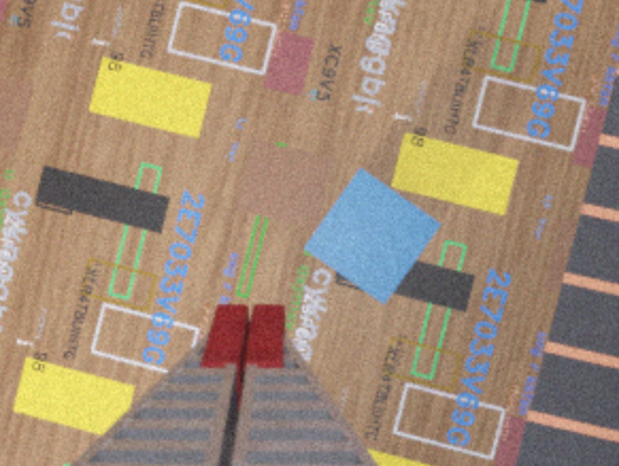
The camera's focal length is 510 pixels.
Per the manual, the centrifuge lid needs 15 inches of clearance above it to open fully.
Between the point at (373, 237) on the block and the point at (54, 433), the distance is 7 inches.
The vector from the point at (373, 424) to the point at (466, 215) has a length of 4 inches.
